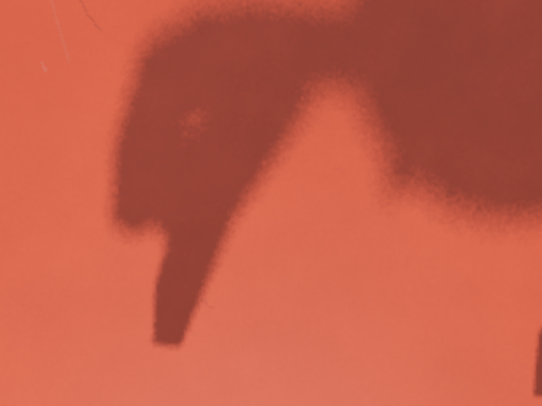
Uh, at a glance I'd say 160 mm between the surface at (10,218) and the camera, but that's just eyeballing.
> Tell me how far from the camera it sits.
118 mm
